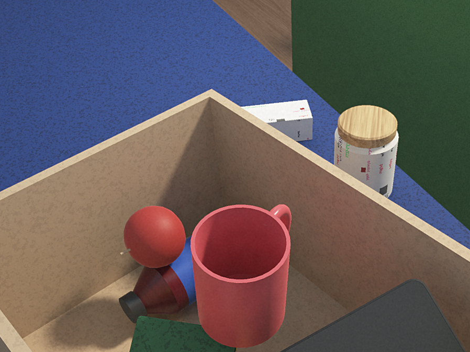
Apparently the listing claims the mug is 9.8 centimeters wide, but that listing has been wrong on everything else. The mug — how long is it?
Estimated 12.1 centimeters.
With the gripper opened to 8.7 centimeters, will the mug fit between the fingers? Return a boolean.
True
